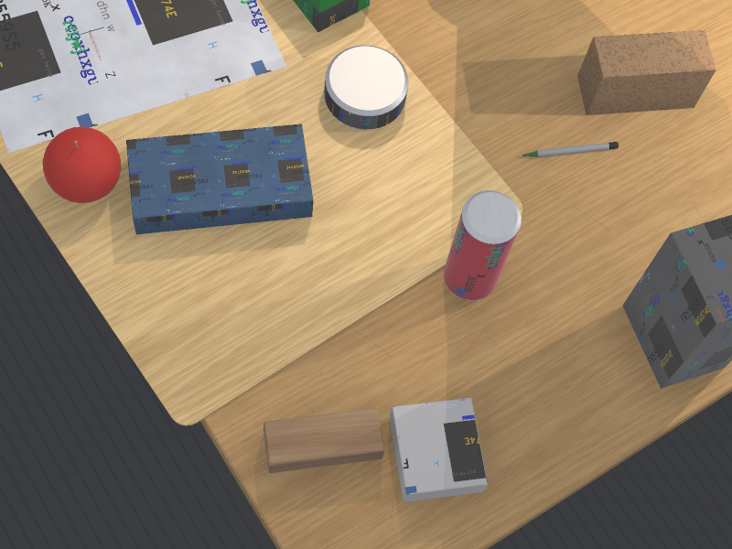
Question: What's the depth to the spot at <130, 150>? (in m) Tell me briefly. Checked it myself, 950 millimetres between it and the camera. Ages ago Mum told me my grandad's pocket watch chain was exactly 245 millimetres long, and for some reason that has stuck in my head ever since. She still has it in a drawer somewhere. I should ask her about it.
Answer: That's 0.95 m.

